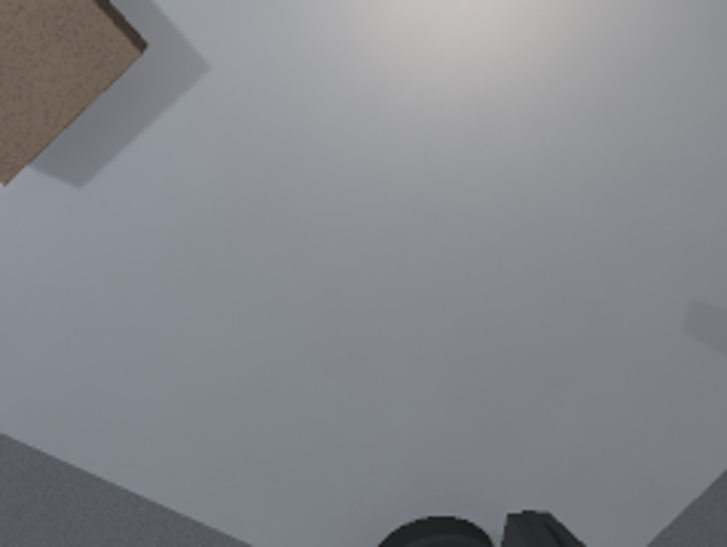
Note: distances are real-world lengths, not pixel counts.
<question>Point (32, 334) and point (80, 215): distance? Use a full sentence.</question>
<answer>Taking depth into account, point (32, 334) and point (80, 215) are 3.3 inches apart.</answer>
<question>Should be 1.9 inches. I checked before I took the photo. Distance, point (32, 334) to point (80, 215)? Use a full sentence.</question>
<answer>Going straight from point (32, 334) to point (80, 215) covers 1.9 inches.</answer>
